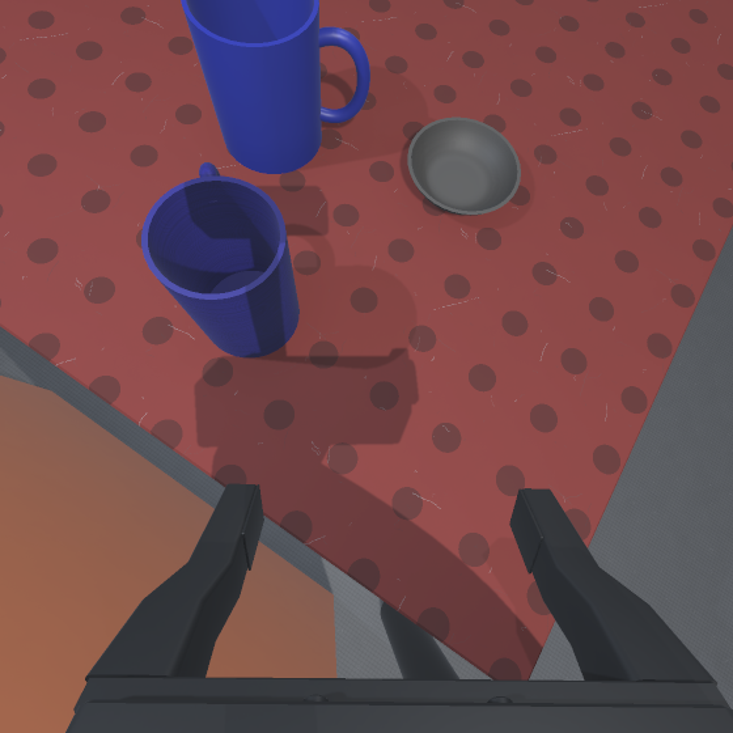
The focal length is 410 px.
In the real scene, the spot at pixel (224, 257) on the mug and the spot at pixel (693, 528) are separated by 154.7cm, point to point.
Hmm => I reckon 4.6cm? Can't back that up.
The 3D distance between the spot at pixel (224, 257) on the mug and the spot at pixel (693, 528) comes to 154.7cm.
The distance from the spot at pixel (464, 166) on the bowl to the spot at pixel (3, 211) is 36.9cm.
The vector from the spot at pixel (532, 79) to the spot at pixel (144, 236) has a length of 39.4cm.
